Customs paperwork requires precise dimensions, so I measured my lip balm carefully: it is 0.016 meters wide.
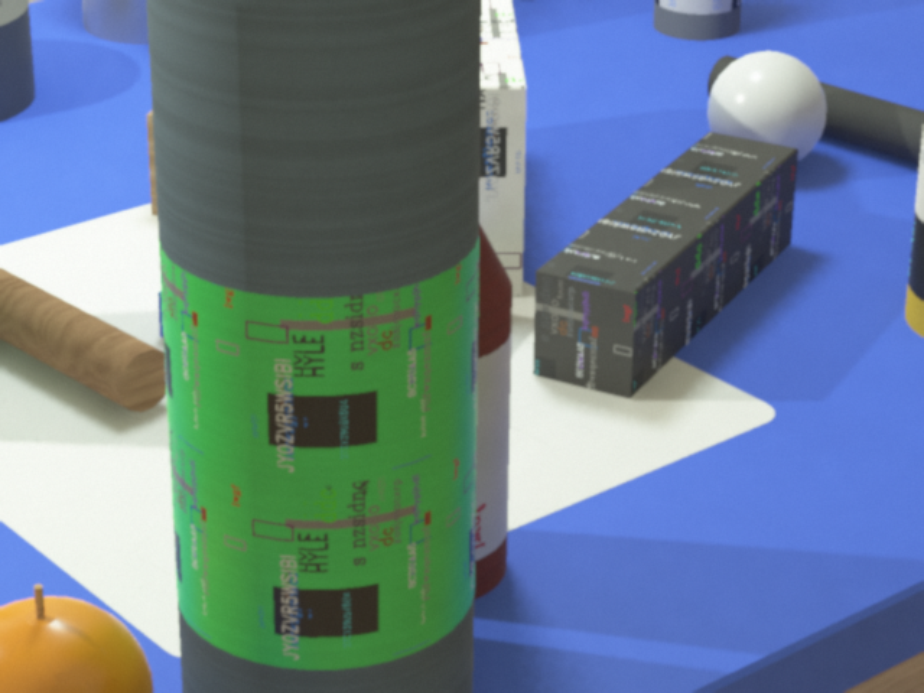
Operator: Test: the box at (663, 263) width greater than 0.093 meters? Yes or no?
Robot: No
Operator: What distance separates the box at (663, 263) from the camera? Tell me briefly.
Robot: Depth: 0.903 meters.
